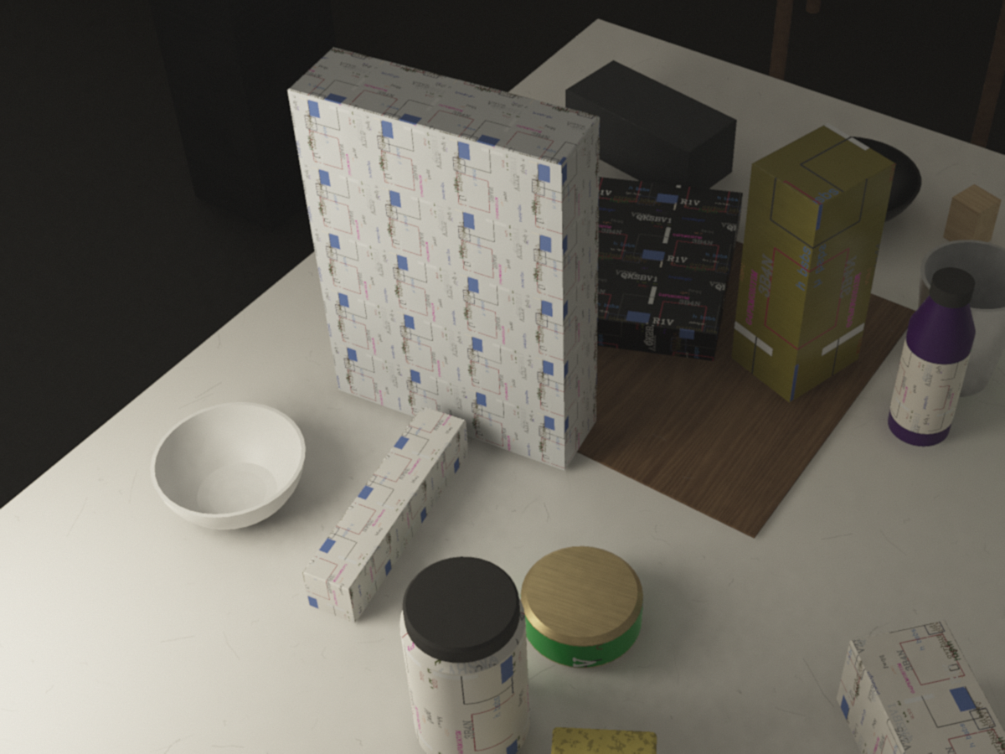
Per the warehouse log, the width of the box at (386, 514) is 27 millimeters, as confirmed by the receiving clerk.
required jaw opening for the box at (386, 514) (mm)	27
